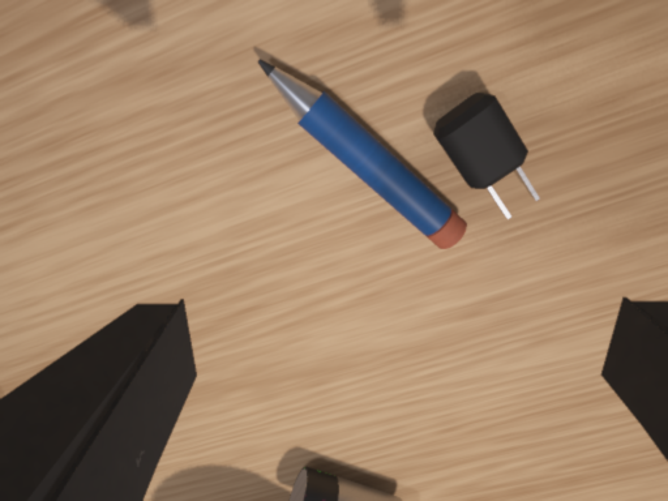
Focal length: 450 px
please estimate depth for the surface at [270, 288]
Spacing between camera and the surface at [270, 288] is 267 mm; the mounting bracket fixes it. 267 mm
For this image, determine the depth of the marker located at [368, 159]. 213 mm
